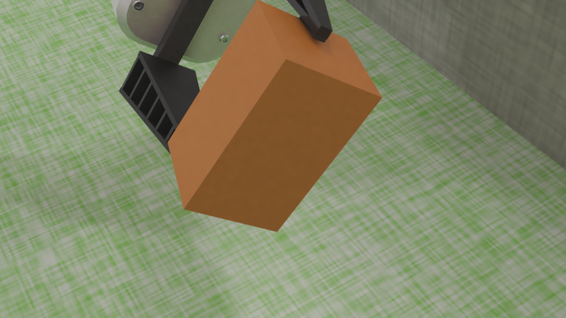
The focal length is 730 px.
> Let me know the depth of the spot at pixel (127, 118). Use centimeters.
56.2 cm
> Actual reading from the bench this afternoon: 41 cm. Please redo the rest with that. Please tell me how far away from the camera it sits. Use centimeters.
41 cm
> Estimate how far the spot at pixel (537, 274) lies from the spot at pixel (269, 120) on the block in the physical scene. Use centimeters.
20.6 cm
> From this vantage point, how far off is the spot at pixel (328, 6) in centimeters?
48.4 cm
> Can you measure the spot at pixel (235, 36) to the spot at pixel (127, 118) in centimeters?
24.4 cm
